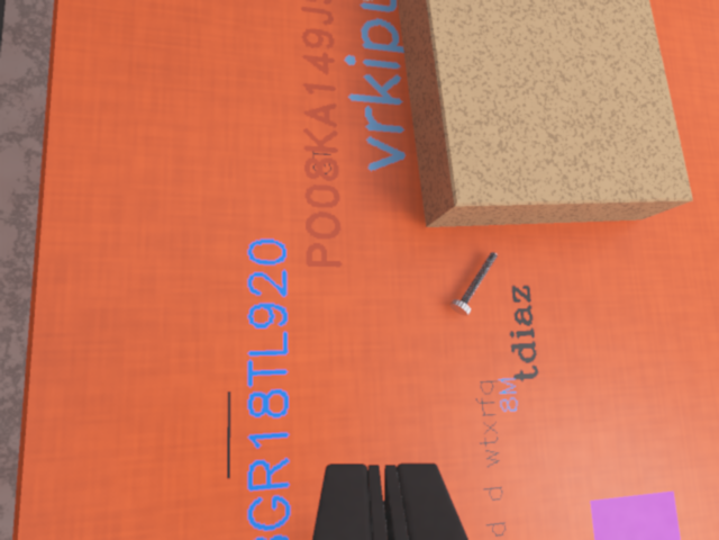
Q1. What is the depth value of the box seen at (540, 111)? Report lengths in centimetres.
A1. 18.4

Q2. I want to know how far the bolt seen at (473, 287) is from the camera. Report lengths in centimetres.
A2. 18.8

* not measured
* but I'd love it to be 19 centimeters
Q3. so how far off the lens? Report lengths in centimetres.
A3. 18.8

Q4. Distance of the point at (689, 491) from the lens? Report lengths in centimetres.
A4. 19.9

